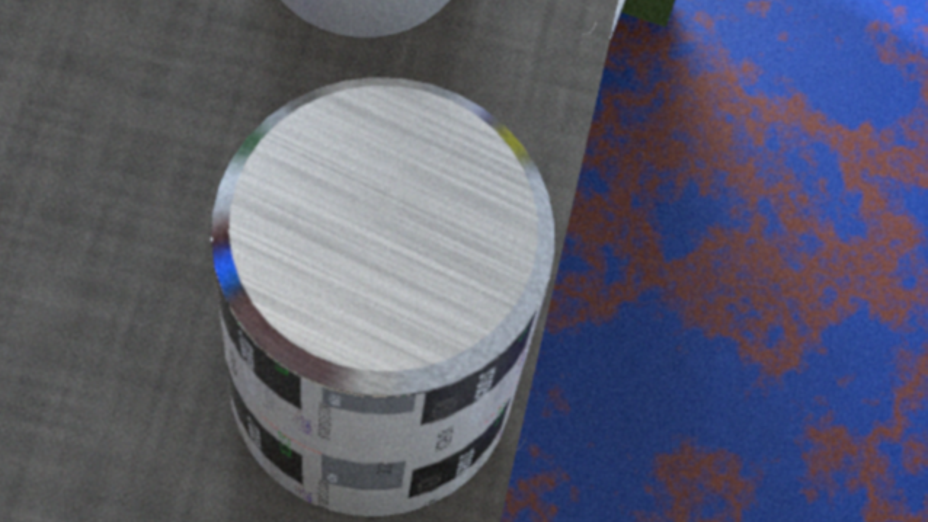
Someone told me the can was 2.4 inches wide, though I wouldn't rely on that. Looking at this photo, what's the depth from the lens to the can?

16.9 inches.

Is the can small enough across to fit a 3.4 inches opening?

Yes.

